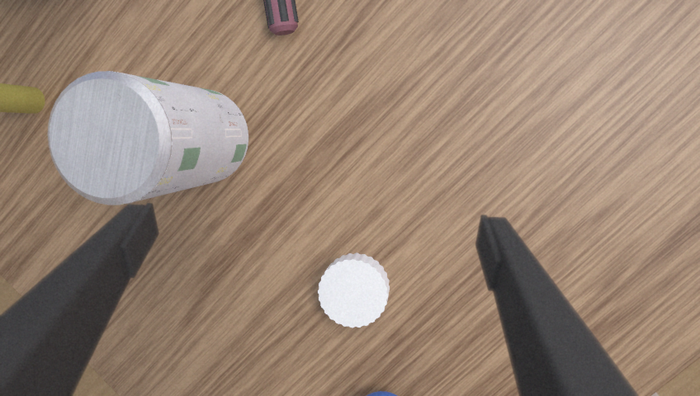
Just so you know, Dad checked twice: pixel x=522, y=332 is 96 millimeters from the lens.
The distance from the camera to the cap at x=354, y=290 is 328 millimeters.
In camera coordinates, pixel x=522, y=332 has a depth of 96 millimeters.
